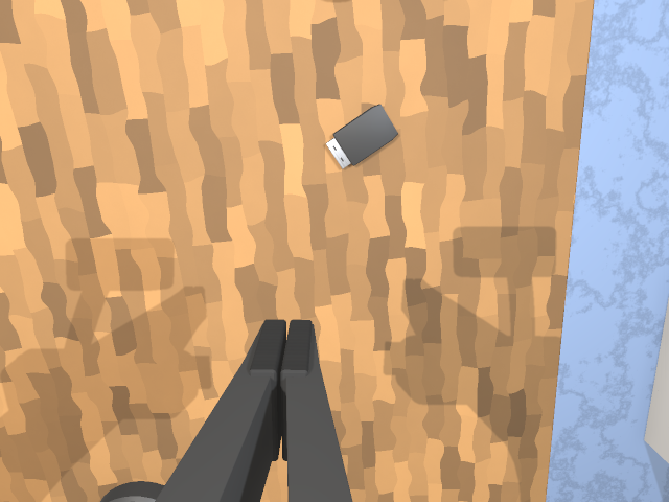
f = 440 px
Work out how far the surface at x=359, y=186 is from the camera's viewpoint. 33.9 centimetres
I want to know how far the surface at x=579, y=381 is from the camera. 142.6 centimetres
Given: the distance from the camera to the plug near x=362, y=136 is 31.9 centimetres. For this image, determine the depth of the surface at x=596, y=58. 113.4 centimetres
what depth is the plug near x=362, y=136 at 31.9 centimetres
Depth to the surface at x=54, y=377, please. 37.3 centimetres
